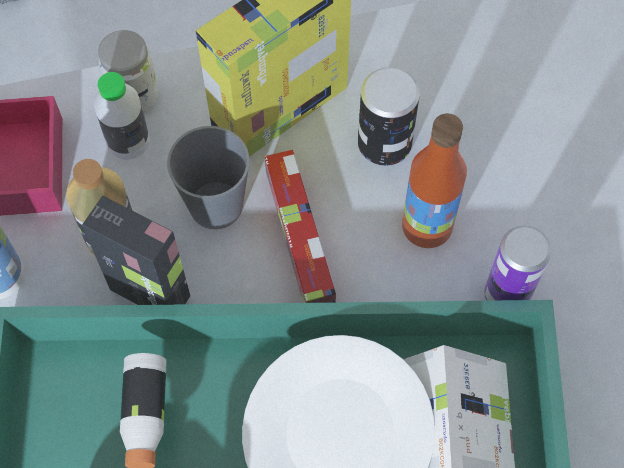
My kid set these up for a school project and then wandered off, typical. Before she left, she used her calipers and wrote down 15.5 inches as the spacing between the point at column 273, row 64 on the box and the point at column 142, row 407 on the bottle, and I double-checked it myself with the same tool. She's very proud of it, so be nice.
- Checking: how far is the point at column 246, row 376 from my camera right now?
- In camera coordinates, the point at column 246, row 376 has a depth of 50 inches.
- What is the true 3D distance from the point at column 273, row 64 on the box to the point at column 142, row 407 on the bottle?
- Measured point to point, the point at column 273, row 64 on the box and the point at column 142, row 407 on the bottle are 15.5 inches apart.
